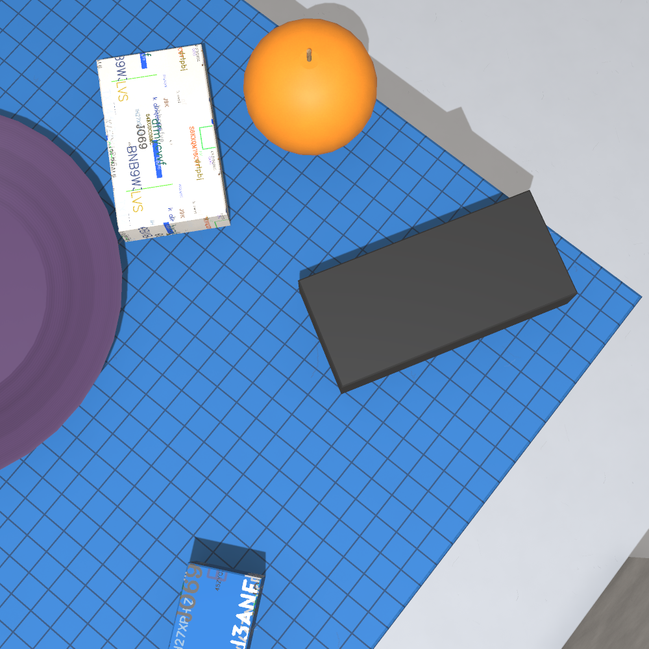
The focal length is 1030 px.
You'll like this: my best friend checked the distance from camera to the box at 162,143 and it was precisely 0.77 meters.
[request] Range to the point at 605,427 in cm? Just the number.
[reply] 183.5
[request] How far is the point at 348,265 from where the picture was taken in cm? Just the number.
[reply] 74.3
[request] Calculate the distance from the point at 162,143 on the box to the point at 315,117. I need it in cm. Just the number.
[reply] 12.4
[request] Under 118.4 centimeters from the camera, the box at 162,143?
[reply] Yes
